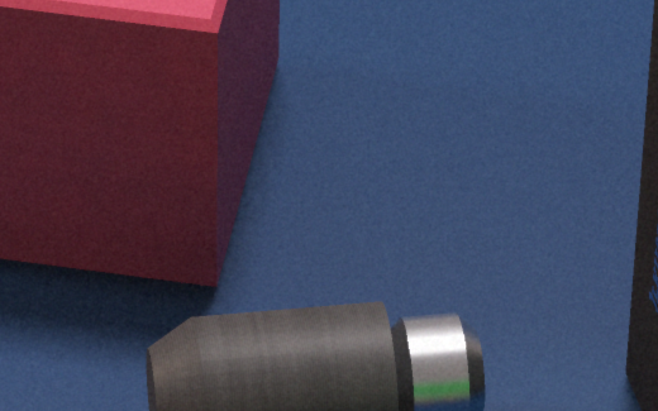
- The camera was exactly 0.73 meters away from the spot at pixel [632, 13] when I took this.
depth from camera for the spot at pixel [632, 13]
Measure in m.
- 0.73 meters
